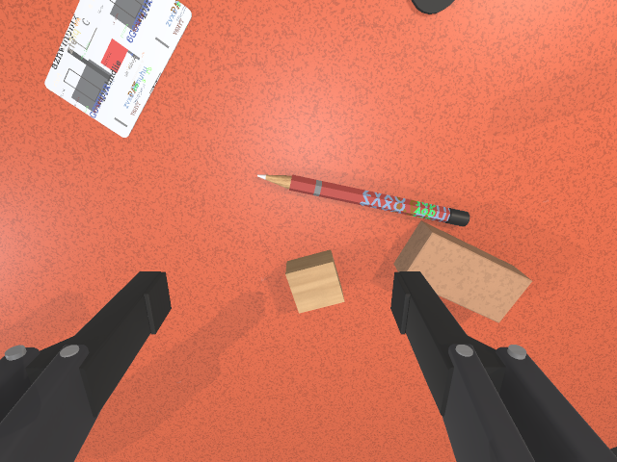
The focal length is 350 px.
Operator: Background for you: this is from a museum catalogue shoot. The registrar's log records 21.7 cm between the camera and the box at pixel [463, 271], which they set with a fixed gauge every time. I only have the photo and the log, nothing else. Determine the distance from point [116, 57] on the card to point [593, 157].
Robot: about 28.4 cm
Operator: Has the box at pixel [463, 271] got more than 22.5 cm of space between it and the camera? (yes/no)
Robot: no
